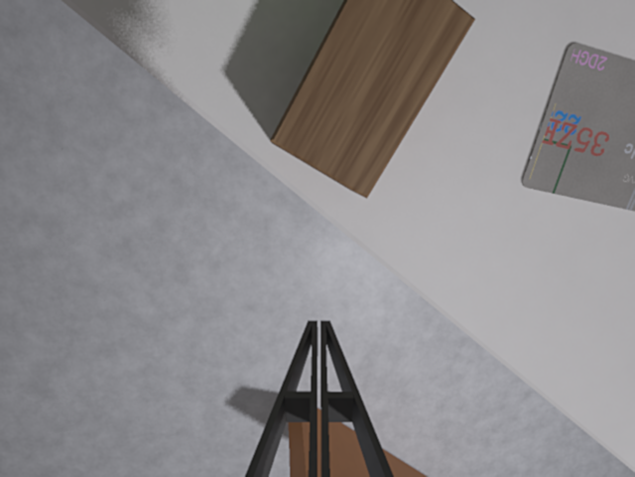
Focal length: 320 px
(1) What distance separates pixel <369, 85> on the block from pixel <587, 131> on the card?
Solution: 100 millimetres
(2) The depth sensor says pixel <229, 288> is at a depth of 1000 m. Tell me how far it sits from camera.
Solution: That 1000 m doesn't fit this picture. I'd estimate 1047 millimetres.
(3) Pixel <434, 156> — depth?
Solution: 124 millimetres
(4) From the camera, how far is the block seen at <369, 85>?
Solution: 91 millimetres
